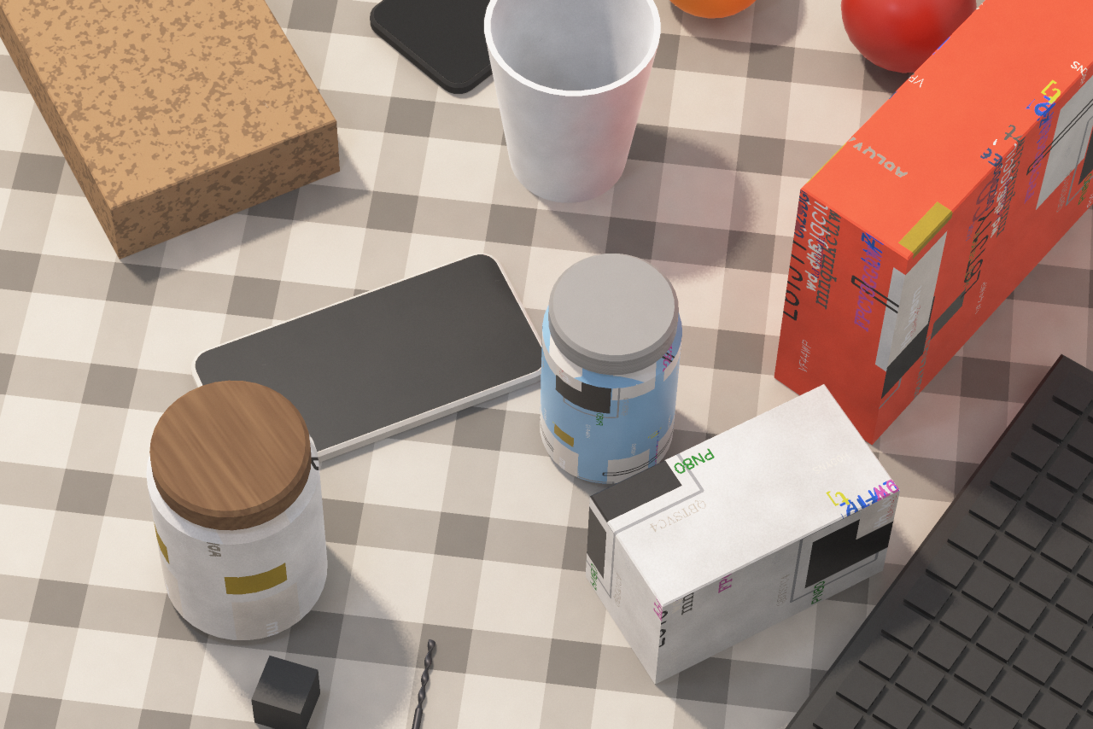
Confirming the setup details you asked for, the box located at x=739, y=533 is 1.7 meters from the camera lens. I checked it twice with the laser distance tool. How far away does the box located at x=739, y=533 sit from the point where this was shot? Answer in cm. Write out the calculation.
Depth ≈ 170.0 cm, as given
There's nothing to calculate: the depth is 170.0 cm.
